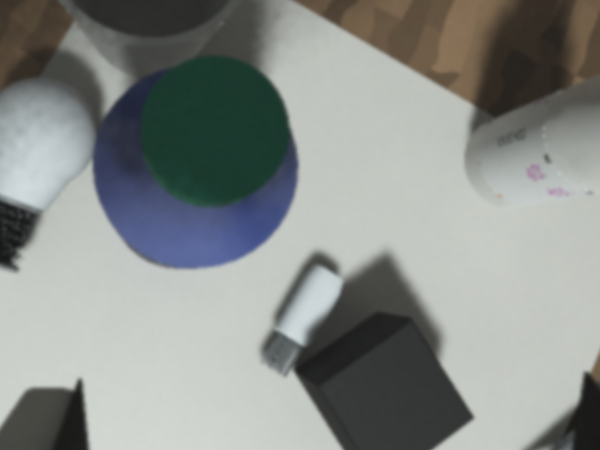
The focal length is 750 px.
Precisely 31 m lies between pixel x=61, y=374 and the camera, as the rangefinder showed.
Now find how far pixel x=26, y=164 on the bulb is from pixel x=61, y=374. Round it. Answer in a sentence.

That's roughly 9cm.

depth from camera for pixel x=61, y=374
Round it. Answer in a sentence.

Roughly 31cm. The 31 m figure must have the wrong number or unit.

